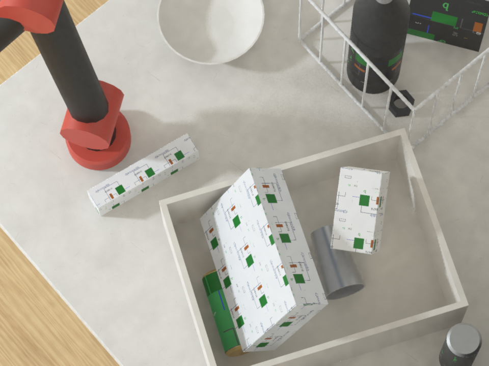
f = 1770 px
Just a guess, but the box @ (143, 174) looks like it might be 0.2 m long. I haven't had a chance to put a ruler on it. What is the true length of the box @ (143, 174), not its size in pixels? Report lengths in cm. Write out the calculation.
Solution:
Depth ≈ 283.0 cm
Opposite edges: (93, 203), (194, 145)
Size in the image = √((194 − 93)² + (203 − 145)²) = 116 px
True size = depth × size in the image / focal length = 283.0 × 116 / 1770 = 18.5 cm
